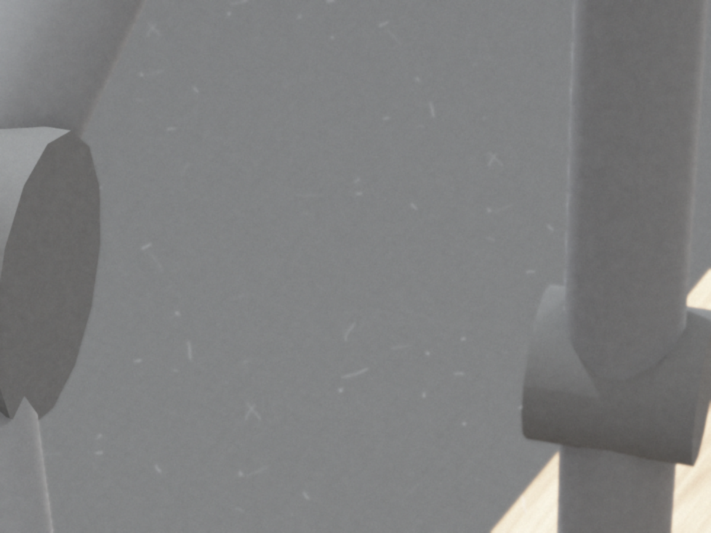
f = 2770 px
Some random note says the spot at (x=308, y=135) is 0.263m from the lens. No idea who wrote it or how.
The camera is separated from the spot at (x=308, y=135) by 2.611m.
